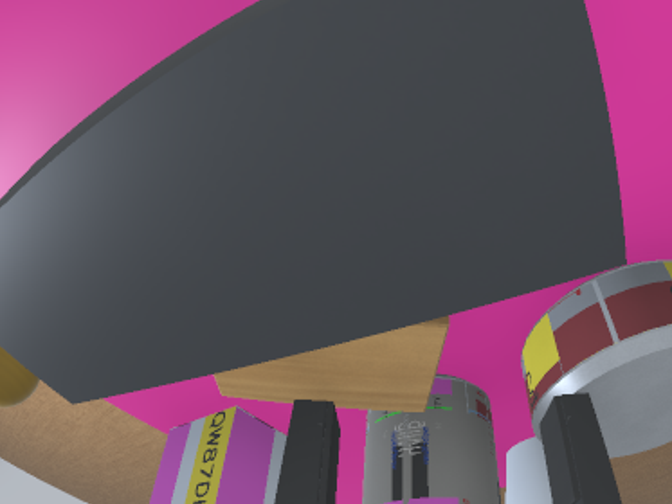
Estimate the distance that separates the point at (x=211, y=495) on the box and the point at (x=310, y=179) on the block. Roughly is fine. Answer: 0.17 metres
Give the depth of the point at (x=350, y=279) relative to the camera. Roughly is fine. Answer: 0.07 metres
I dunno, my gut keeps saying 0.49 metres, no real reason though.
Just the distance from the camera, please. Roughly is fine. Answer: 0.07 metres
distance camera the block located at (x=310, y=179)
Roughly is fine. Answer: 0.06 metres
